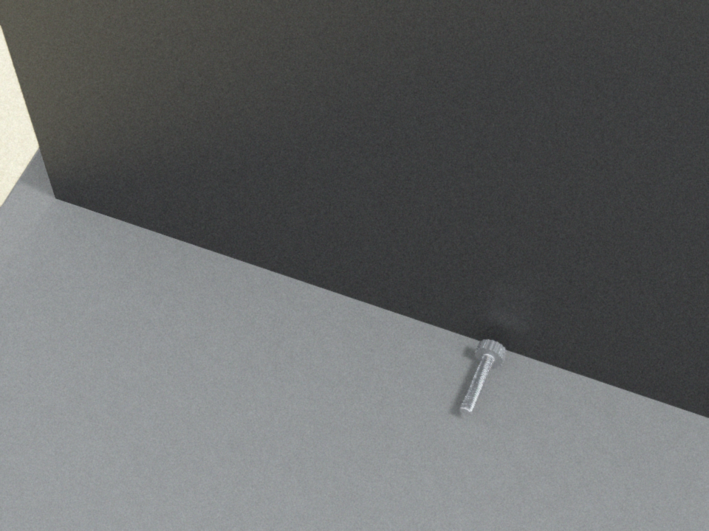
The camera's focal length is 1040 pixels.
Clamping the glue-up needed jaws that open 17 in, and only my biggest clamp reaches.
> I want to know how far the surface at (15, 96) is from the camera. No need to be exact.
Approximately 47 in.
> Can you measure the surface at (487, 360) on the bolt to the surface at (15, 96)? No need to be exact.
Approximately 41 in.
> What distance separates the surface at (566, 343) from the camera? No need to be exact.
Approximately 10 in.
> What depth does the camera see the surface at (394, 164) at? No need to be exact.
Approximately 9 in.
